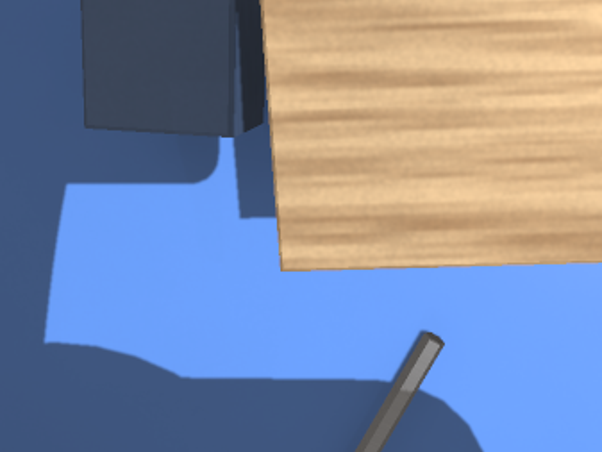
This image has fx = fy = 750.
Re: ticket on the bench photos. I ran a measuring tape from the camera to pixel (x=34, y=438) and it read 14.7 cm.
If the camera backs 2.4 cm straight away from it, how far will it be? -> 17.1 cm
